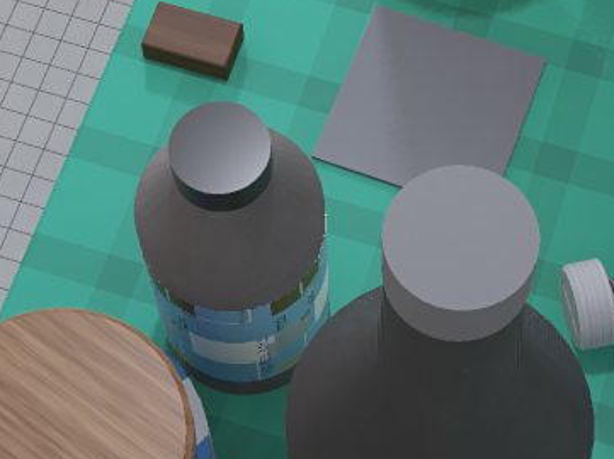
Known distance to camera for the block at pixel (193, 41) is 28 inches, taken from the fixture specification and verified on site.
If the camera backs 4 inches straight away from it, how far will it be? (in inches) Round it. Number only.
32
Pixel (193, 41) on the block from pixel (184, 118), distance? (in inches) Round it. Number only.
6
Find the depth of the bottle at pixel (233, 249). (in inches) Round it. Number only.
22
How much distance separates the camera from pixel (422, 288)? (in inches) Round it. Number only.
14
